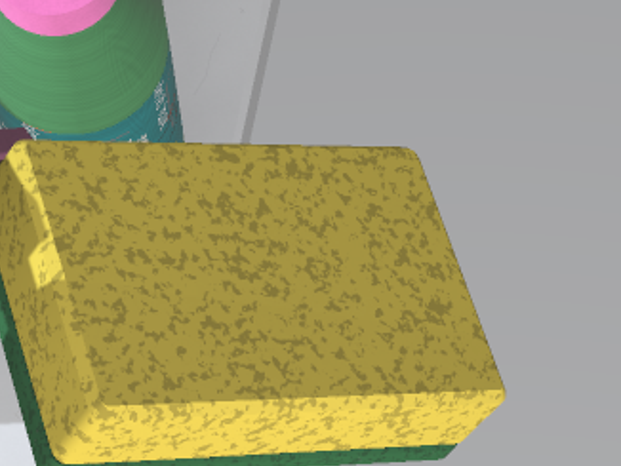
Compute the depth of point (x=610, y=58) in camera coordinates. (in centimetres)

156 cm

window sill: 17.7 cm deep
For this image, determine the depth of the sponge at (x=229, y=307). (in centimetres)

54.1 cm

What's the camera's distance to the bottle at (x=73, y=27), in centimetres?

61.8 cm

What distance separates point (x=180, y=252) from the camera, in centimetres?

54.2 cm

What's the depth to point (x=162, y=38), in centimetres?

65.4 cm

